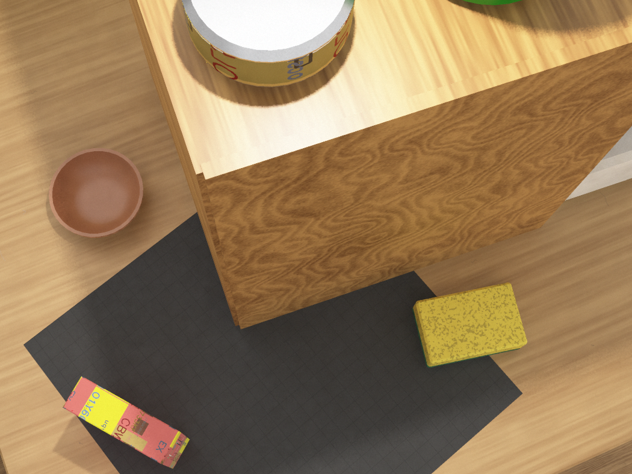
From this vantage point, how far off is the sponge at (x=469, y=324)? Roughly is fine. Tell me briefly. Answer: Roughly 79 cm.
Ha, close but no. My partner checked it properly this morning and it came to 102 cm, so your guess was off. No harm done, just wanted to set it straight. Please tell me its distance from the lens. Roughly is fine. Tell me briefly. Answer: That's 102 cm.
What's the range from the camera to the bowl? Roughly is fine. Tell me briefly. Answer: 109 cm.
